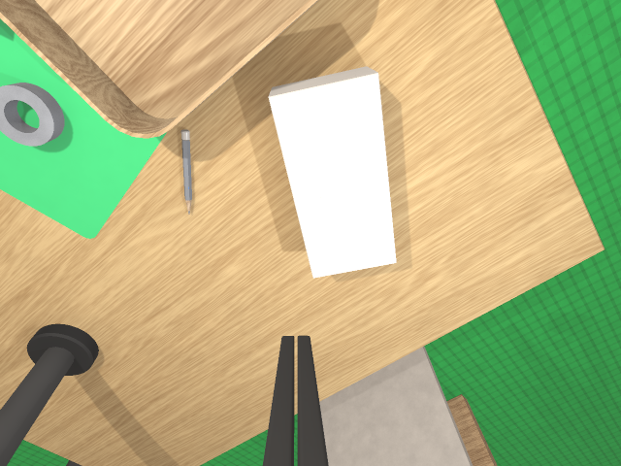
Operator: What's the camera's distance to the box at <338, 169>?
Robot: 34.9 centimeters.
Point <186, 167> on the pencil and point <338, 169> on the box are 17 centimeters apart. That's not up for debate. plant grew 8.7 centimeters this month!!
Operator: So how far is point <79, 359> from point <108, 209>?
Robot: 25.3 centimeters.
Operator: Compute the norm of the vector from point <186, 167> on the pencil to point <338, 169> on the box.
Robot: 17 centimeters.
